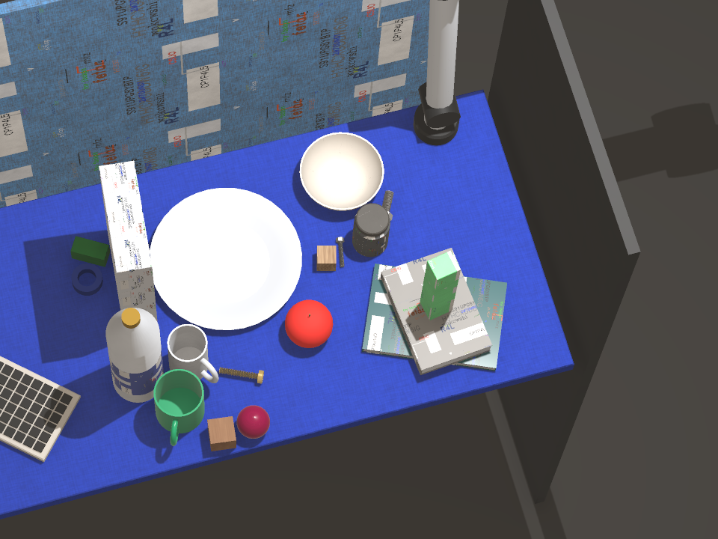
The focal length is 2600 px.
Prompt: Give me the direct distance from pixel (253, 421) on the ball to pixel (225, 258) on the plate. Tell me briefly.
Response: Straight line: 0.32 m.

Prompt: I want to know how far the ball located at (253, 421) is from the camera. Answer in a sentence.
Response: It's roughly 4.39 m from the lens.

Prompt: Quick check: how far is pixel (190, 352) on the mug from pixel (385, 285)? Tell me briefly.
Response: 0.36 m or so.

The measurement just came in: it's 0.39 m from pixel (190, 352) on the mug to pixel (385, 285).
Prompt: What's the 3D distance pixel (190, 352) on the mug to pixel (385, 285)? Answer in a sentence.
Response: It comes to 0.39 m.

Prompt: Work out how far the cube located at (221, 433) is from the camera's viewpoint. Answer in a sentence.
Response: That's 4.8 m.

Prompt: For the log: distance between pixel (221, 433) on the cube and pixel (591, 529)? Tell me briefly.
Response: Straight line: 1.29 m.

